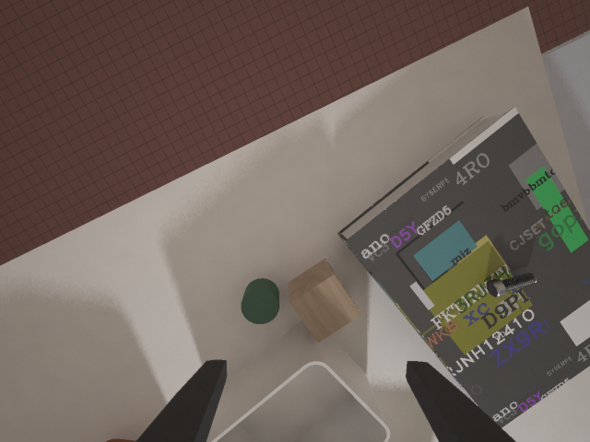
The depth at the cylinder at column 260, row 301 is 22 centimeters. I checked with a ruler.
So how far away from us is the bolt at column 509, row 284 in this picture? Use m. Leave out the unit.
0.211
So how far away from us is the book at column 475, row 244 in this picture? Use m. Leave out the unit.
0.215
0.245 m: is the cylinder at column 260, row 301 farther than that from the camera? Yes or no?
No
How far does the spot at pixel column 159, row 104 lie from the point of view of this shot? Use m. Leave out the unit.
0.84
